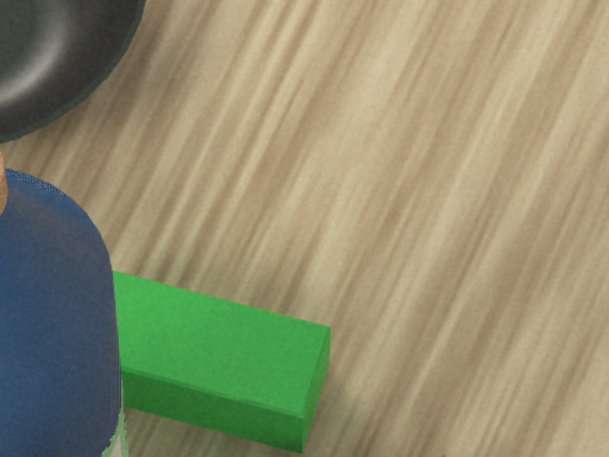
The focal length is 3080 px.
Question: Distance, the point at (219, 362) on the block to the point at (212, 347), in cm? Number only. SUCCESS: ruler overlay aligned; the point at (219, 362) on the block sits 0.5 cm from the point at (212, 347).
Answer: 0.5

